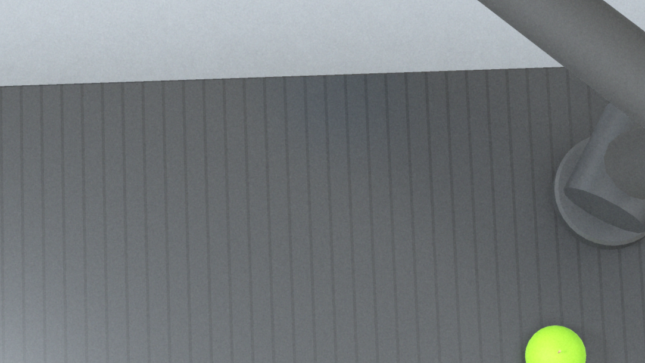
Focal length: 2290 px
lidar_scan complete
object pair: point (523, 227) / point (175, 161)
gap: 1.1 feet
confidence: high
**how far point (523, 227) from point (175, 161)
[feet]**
1.1

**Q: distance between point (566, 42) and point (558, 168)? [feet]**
1.1

